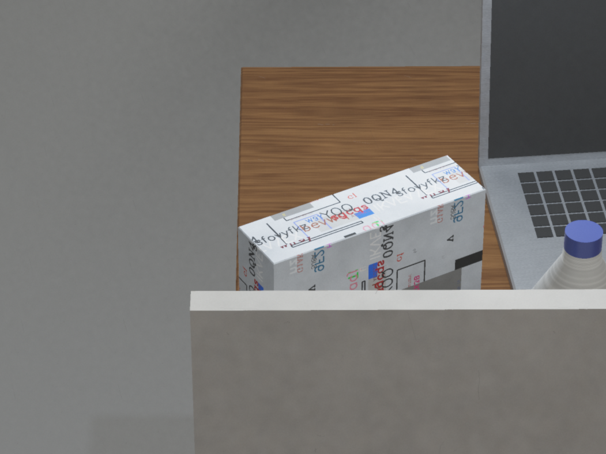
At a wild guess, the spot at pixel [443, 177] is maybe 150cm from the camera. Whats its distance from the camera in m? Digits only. 2.08
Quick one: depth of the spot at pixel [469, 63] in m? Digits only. 4.34
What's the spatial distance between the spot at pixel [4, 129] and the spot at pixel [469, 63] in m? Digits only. 0.8
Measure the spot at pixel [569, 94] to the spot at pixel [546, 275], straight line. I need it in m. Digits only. 0.57
